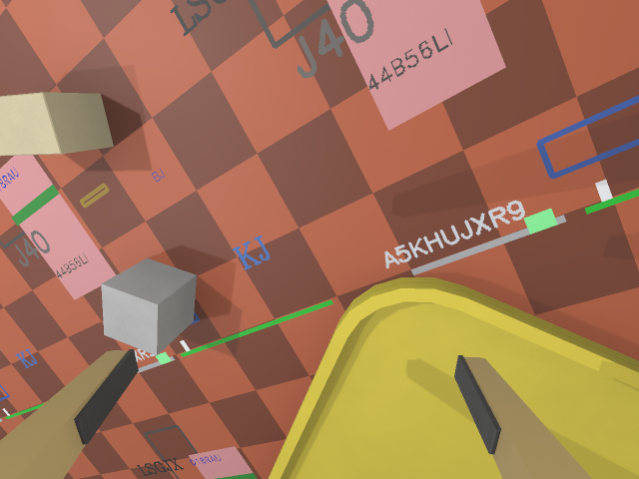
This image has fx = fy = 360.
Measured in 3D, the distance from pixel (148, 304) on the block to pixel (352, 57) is 6.3 inches.
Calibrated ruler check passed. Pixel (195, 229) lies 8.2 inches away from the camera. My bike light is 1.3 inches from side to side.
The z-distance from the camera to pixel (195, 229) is 8.2 inches.
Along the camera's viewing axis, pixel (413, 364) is 7.8 inches out.
